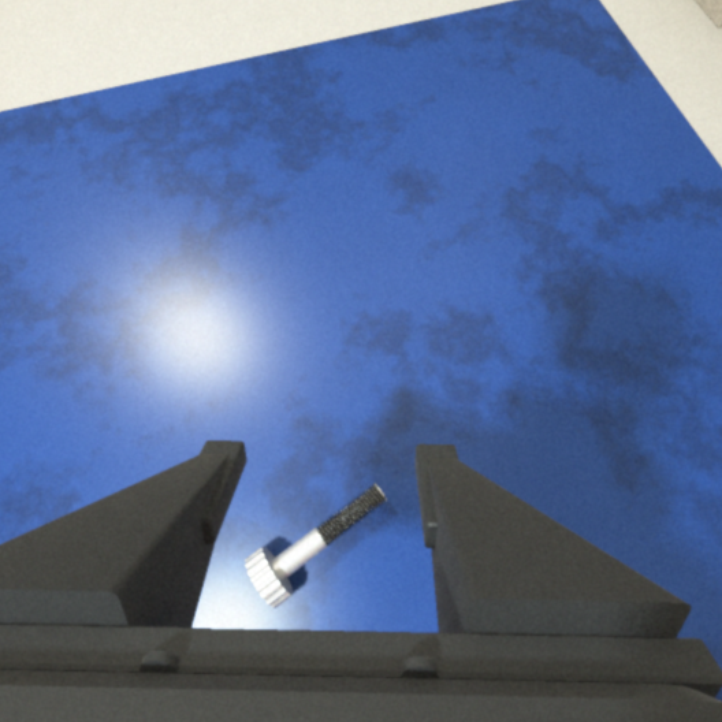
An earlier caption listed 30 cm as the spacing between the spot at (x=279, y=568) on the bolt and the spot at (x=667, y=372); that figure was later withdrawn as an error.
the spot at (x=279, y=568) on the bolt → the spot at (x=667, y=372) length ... 26 cm
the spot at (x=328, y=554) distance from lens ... 25 cm
